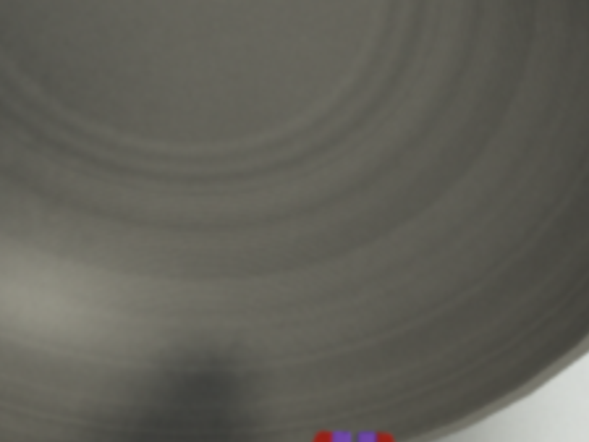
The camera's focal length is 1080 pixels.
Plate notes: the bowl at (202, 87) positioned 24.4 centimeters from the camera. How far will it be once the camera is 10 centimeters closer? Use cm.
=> 14.4 centimeters
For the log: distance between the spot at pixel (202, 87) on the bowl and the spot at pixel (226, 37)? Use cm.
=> 1.4 centimeters
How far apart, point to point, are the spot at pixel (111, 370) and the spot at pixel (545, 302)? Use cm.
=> 10.7 centimeters
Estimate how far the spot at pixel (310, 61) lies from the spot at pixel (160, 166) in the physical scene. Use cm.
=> 4.7 centimeters
